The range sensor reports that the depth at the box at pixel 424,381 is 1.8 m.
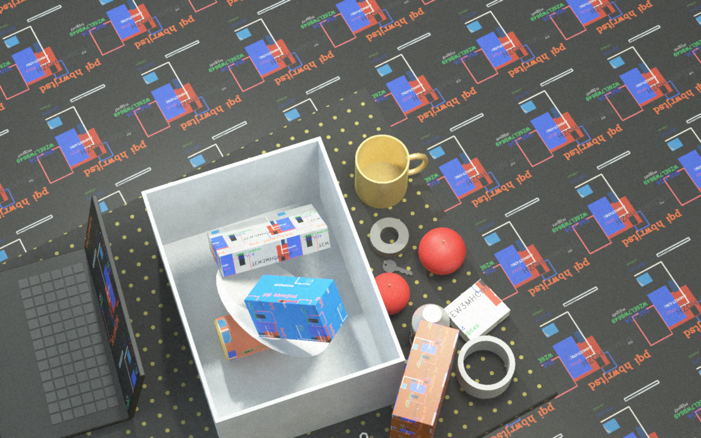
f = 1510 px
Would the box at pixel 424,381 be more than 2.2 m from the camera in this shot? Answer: no
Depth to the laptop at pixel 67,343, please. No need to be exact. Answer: 2 m
